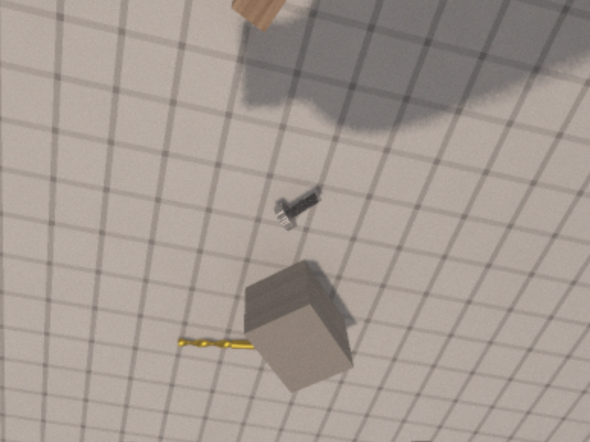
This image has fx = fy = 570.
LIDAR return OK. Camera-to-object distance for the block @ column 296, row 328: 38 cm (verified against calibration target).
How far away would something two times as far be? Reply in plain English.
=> That would be 76 cm.
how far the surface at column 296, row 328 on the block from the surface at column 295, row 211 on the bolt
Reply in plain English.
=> Taking depth into account, the surface at column 296, row 328 on the block and the surface at column 295, row 211 on the bolt are 7.8 cm apart.
